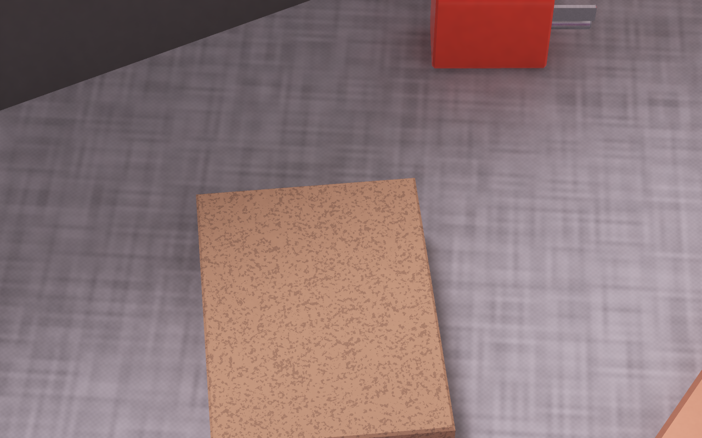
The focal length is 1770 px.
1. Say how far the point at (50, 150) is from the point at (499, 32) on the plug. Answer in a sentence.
The Euclidean distance from the point at (499, 32) on the plug to the point at (50, 150) measures 15.7 cm.
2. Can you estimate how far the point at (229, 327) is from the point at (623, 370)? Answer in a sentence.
The distance from the point at (623, 370) to the point at (229, 327) is 12.2 cm.
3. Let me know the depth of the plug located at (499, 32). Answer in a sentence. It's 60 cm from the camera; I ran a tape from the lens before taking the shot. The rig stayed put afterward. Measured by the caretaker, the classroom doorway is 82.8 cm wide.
Measured from the camera, the plug located at (499, 32) is 60 cm away.
